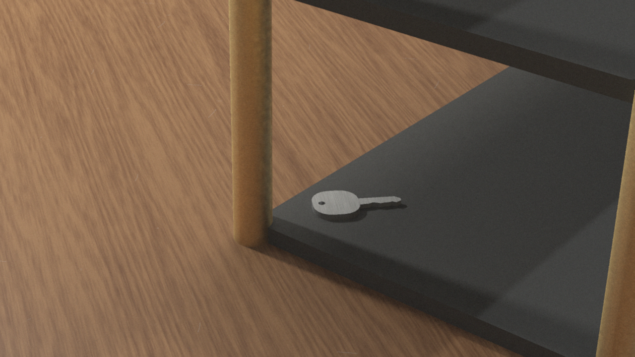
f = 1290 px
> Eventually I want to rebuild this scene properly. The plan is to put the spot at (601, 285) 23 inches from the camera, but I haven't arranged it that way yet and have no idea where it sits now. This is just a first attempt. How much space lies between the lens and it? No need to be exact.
It's roughly 26 inches from the lens.
